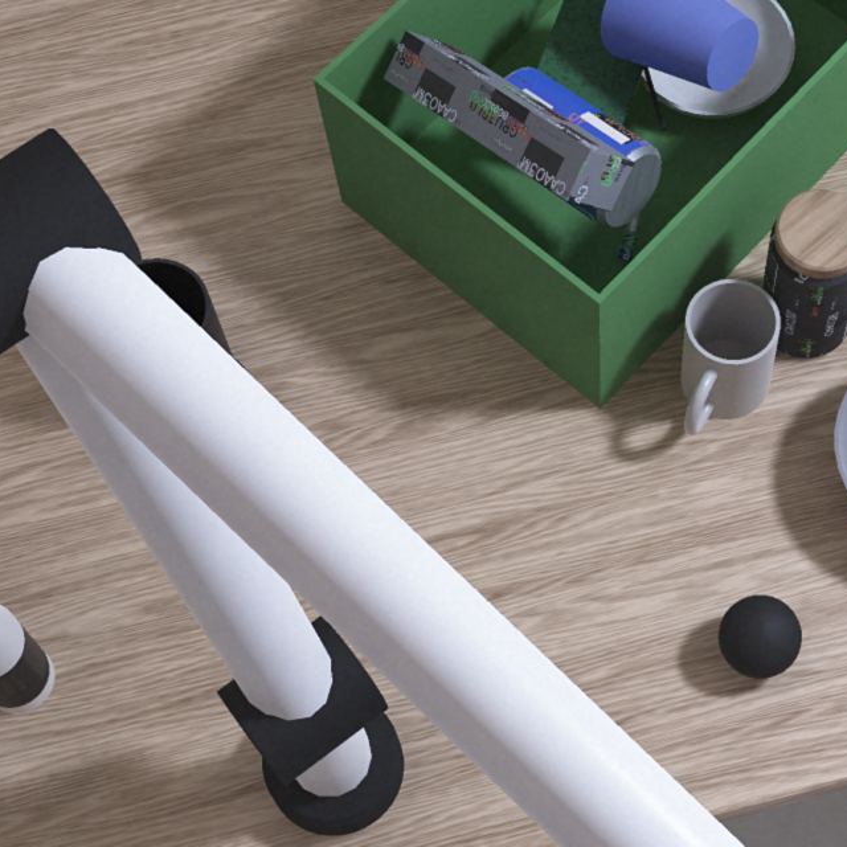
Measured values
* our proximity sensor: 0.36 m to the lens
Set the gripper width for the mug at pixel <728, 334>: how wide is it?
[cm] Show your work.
Distance from the camera ~ 142.6 cm
Opposite edges: (683, 354), (773, 362)
Span in the image = sqrt((773 - 683)**2 + (362 - 354)**2) = 90 px
Focal length ~ 2070 px
True span = distance from the camera * span in the image / focal length = 142.6 * 90 / 2070 = 6.2 cm
